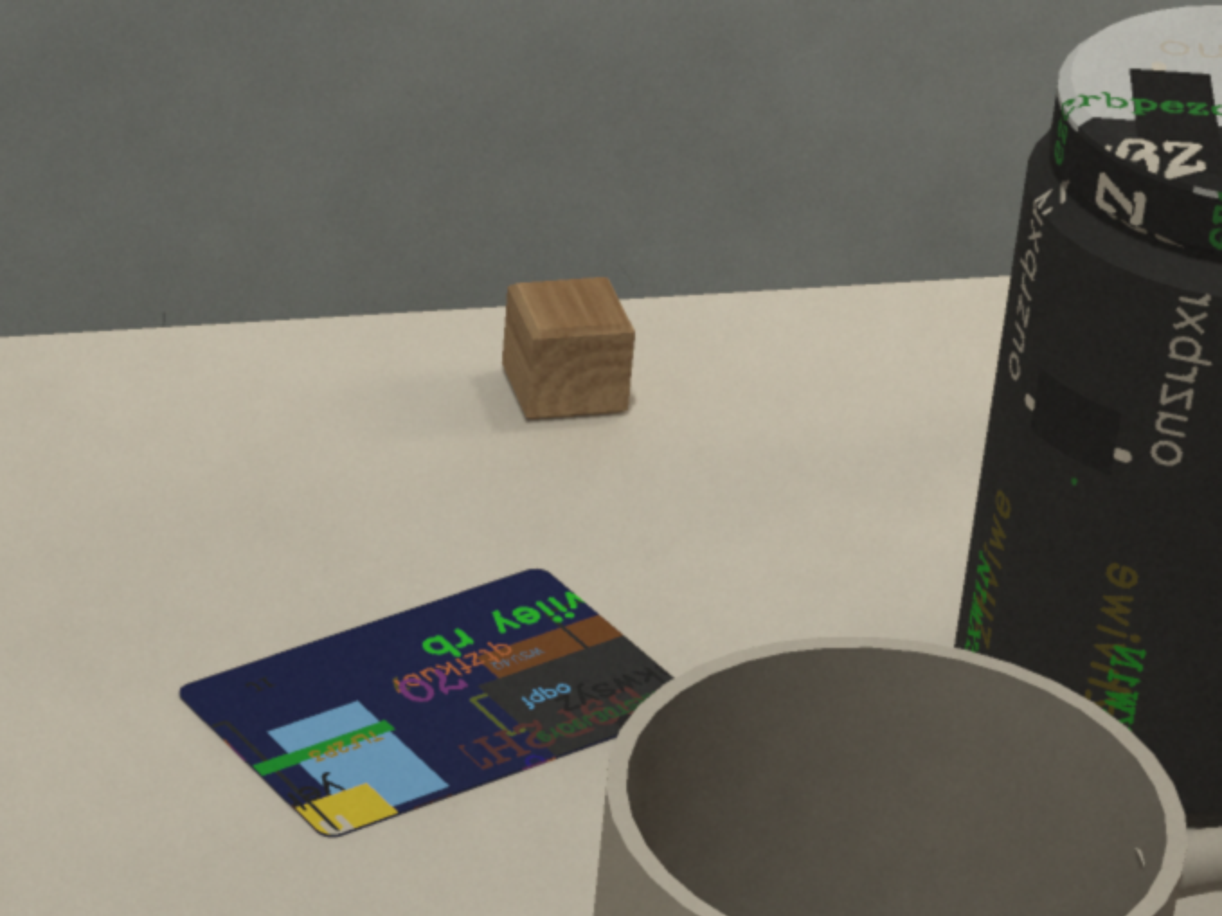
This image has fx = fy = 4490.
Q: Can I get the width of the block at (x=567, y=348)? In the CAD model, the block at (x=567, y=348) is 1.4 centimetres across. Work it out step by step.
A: Physical size = 1.4 cm (as stated)
So the width is 1.4 cm.
